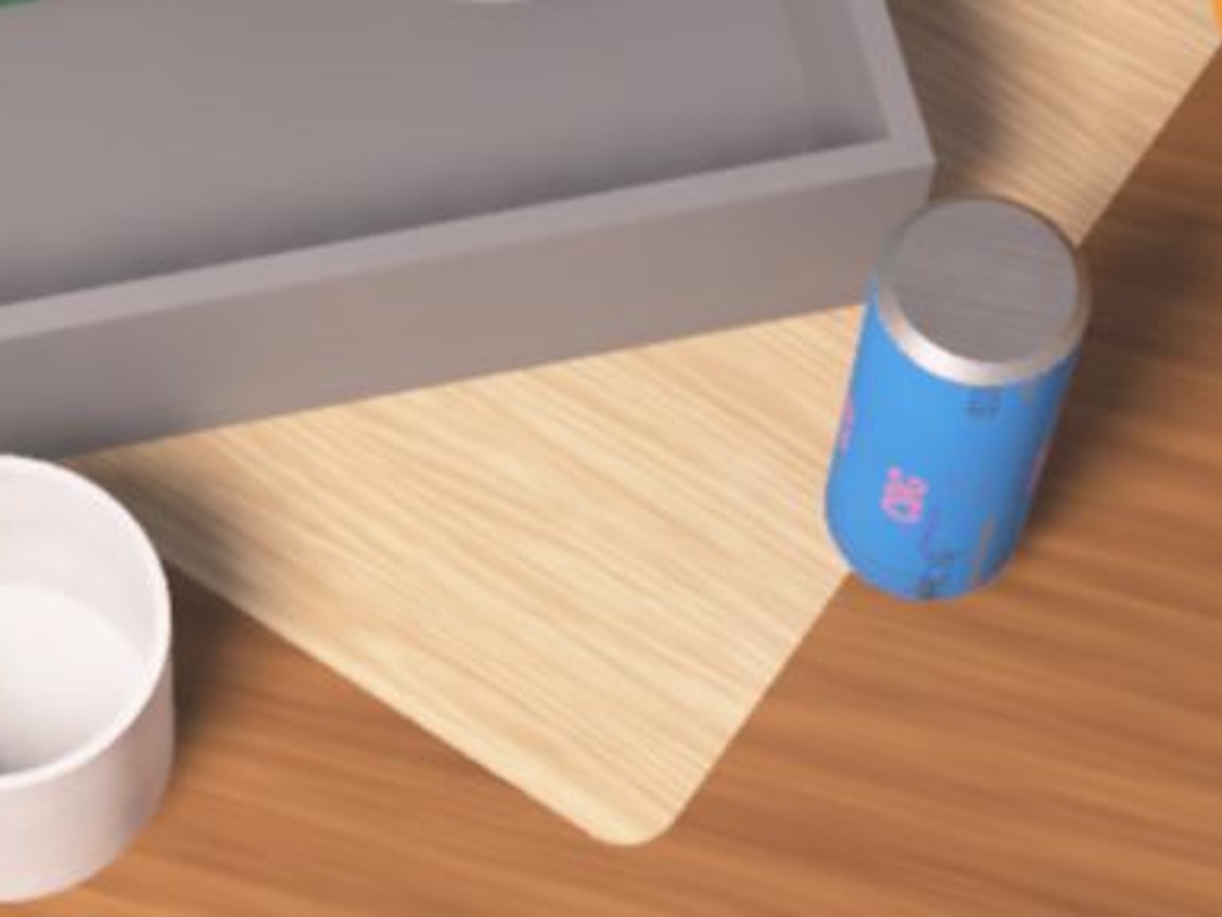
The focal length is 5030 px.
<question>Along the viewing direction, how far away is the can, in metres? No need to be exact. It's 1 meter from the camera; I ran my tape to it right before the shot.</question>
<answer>1 meter</answer>
